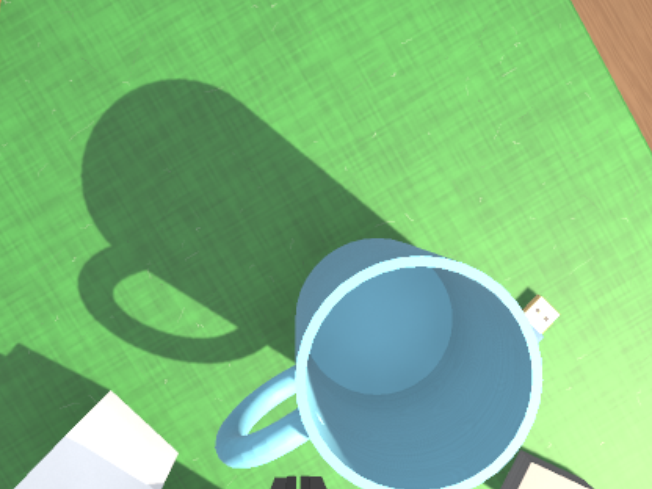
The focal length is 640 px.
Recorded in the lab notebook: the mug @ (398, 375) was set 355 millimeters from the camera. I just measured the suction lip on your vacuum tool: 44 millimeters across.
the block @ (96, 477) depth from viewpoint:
304 millimeters
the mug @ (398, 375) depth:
355 millimeters
